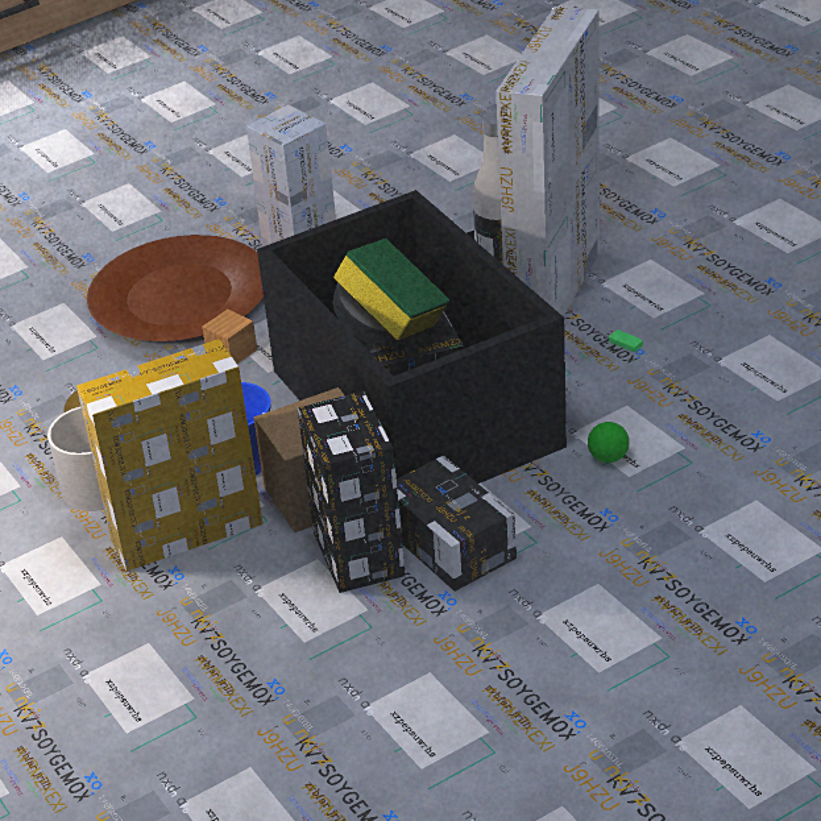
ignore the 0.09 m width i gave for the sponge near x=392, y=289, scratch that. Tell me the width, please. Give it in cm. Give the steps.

Depth ≈ 198.9 cm
Opposite edges: (368, 311), (413, 266)
Apparent size = sqrt((413 - 368)^2 + (311 - 266)^2) = 64 px
Focal length ≈ 1870 px
Physical size = depth * apparent size / focal length = 198.9 * 64 / 1870 = 6.8 cm
